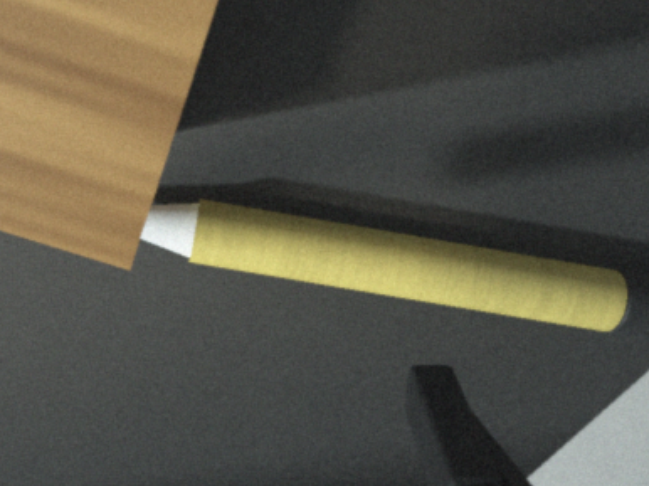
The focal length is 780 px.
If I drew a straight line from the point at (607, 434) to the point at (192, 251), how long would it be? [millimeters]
1166
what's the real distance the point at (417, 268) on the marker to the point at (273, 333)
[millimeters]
40
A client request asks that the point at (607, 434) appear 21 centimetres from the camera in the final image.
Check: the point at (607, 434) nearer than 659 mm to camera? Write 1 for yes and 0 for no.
0
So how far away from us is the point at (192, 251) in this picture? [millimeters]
160
